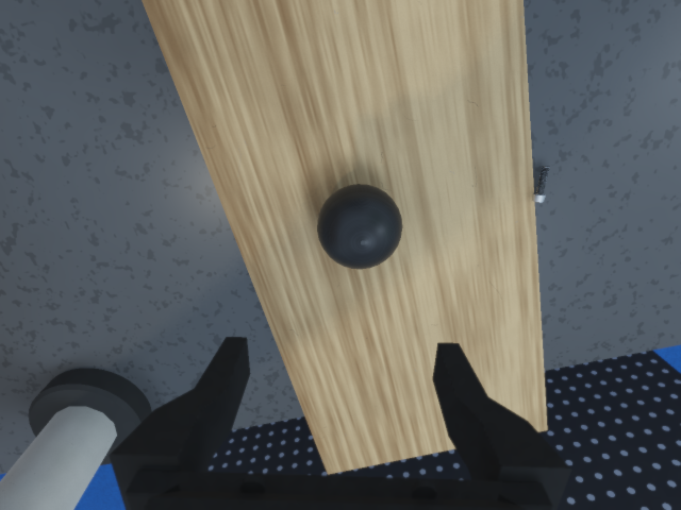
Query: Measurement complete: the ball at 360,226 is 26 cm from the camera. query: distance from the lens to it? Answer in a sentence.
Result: The distance between the lens and the ball at 360,226 is 26 cm.
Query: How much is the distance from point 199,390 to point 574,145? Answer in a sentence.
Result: A straight line from point 199,390 to point 574,145 would be 31.5 cm long.
